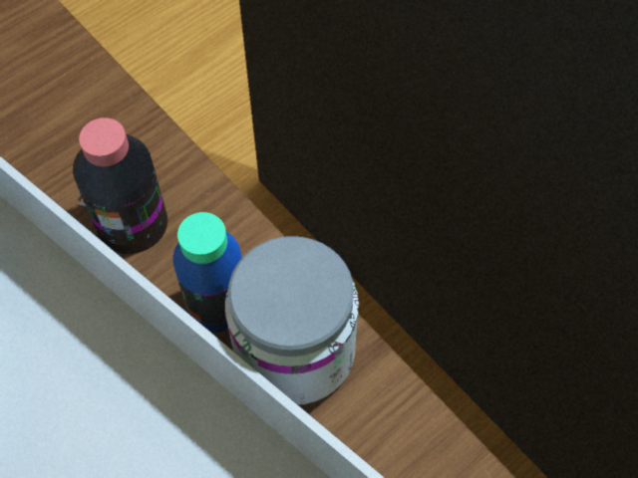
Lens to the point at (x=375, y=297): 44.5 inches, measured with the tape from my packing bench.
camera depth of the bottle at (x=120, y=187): 20.5 inches
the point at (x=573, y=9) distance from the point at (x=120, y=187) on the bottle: 10.8 inches
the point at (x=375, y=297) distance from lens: 44.5 inches
